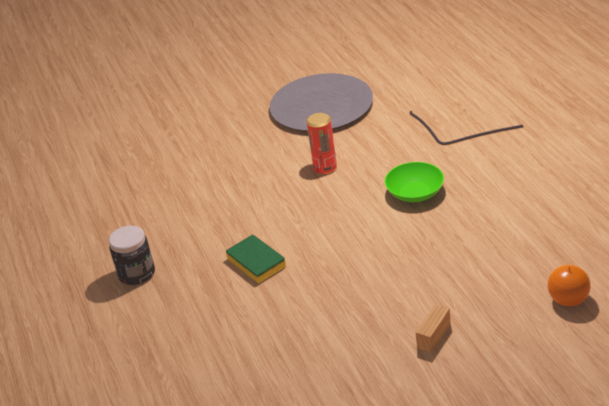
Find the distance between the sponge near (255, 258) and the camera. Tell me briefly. Roughly 2.2 metres from the viewpoint.
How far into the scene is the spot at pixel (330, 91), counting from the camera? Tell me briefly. Depth: 2.7 metres.
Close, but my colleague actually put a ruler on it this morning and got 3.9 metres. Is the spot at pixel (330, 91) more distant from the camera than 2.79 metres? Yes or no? Yes
